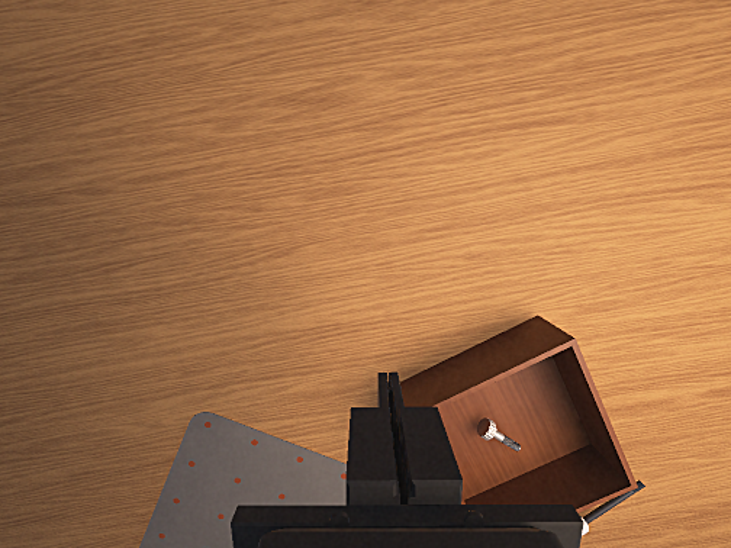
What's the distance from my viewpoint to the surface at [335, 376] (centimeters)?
25.2
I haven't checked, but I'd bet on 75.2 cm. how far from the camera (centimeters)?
25.2
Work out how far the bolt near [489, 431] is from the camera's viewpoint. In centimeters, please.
24.5
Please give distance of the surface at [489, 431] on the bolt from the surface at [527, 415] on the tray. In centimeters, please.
3.7
